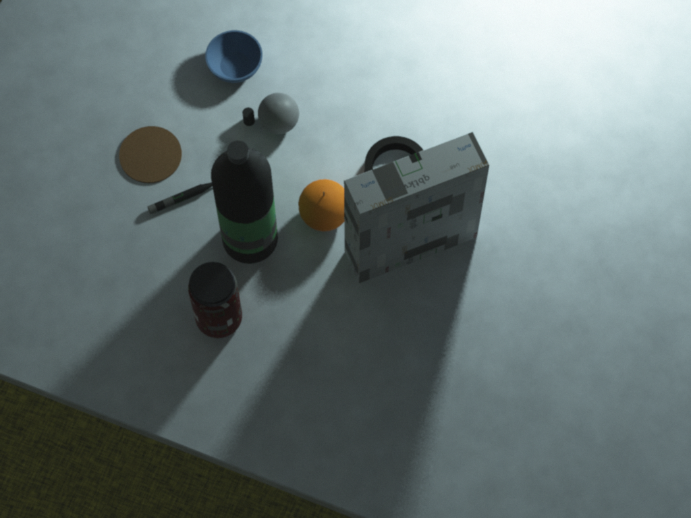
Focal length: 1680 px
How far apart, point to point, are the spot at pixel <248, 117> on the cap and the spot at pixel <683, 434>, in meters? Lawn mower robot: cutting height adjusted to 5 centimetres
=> About 0.84 m
